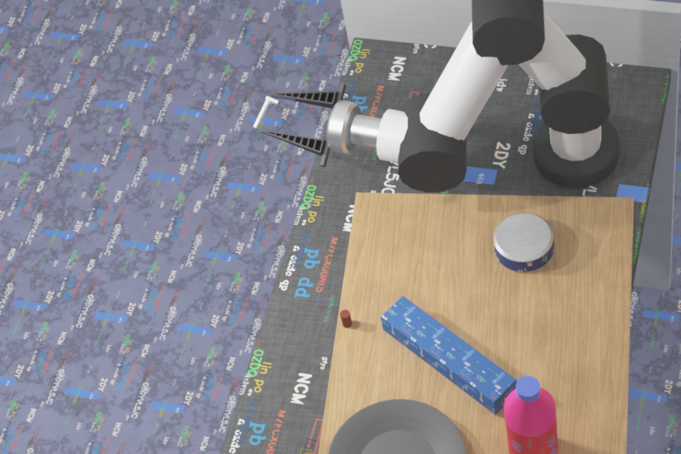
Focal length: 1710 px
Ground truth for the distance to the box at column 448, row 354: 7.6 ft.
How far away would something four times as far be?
30.4 ft

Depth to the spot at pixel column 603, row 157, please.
8.1 ft

